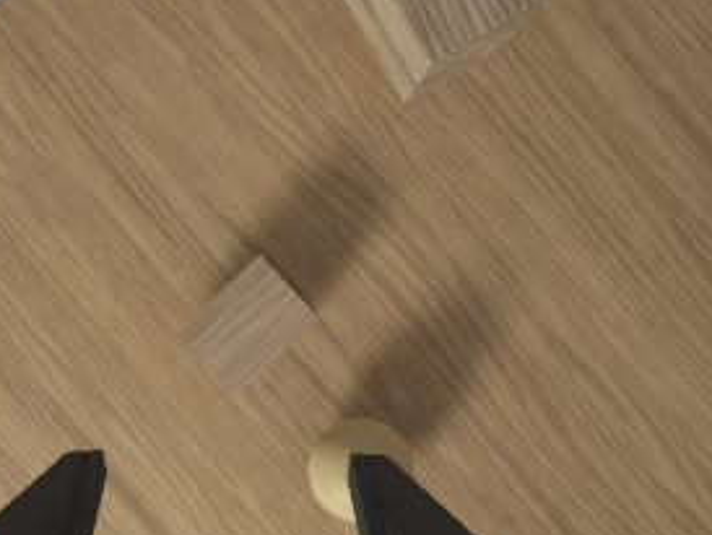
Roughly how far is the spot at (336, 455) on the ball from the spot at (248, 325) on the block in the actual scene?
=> ~0.06m.
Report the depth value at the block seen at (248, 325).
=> ~0.25m.
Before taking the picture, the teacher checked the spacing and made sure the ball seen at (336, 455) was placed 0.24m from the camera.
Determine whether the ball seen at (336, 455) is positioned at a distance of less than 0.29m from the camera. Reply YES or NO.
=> YES.
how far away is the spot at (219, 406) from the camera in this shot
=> ~0.27m.
